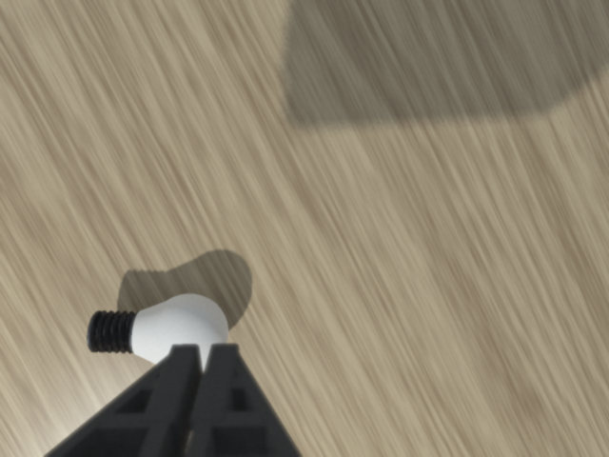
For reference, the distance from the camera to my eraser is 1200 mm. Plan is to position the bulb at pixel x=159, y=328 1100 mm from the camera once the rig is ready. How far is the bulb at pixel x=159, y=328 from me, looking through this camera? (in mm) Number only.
162

